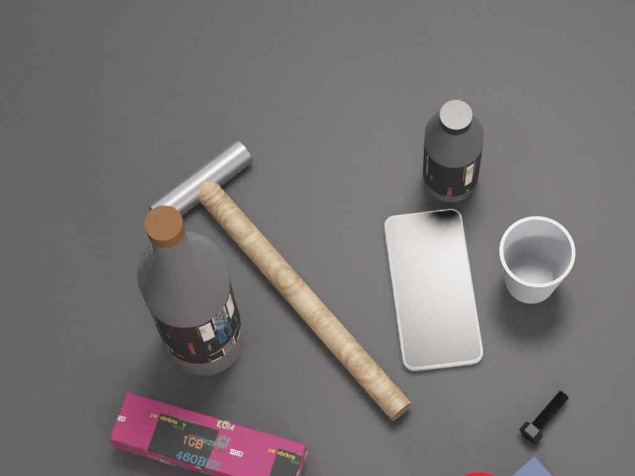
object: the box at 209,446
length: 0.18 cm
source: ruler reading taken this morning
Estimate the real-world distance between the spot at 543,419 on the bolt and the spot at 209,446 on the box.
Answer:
0.31m
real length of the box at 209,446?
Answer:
0.18 cm can't be right. It looks like about 0.18m.
